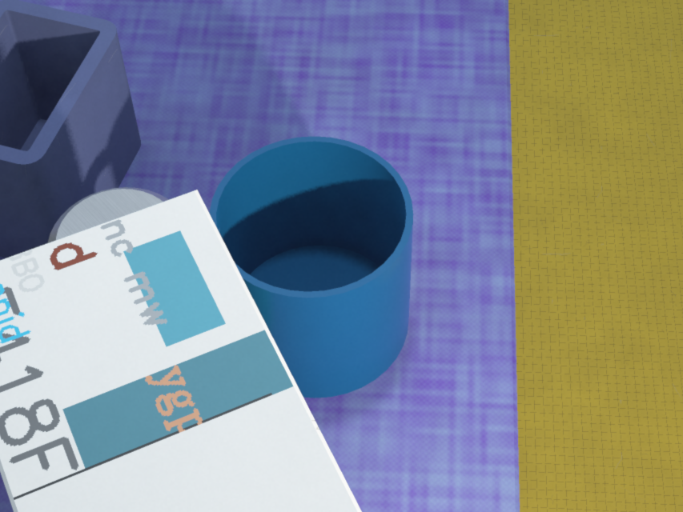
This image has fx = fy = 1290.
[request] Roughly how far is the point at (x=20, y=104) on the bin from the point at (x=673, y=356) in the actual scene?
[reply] about 1036 millimetres
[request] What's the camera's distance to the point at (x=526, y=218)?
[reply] about 1641 millimetres
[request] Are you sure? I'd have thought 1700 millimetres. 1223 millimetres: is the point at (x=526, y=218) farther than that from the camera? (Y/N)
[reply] Y
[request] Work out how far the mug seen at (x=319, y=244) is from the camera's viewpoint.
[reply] about 635 millimetres
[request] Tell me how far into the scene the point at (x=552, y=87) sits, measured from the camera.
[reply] about 1774 millimetres
